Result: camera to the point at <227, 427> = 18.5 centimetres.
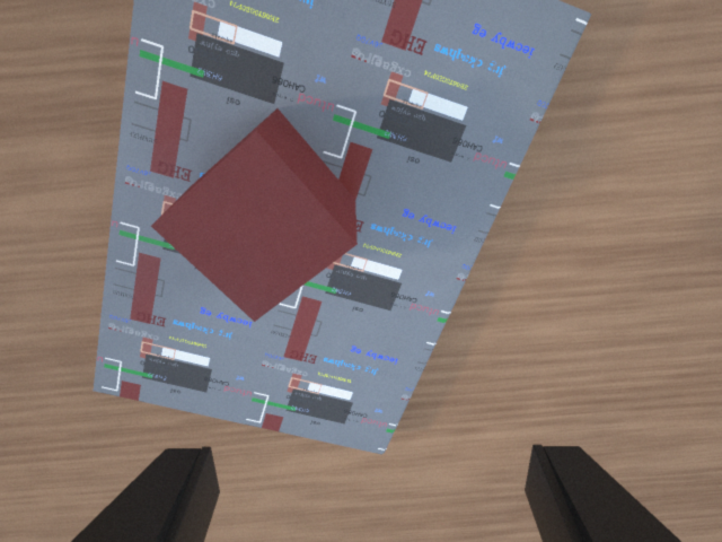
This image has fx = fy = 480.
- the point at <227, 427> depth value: 18.5 centimetres.
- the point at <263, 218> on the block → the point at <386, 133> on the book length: 4.4 centimetres.
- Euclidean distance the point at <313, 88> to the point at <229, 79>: 2.1 centimetres.
